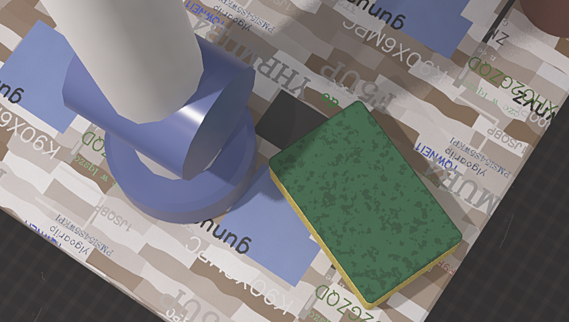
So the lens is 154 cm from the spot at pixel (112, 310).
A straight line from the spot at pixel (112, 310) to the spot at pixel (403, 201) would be 87 cm long.
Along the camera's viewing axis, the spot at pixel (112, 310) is 154 cm out.
